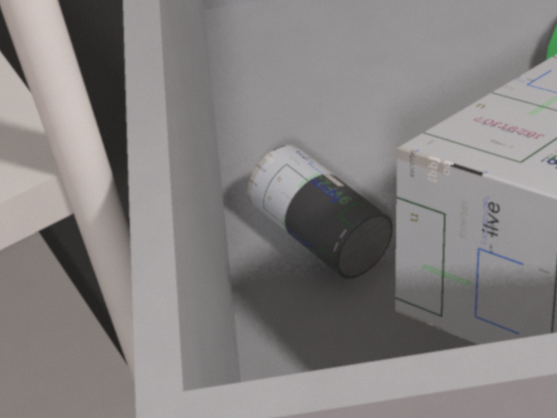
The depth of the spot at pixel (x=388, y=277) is 58 cm.
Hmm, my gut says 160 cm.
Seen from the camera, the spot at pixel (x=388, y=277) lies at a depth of 58 cm.
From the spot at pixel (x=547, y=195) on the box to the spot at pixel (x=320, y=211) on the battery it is 16 cm.
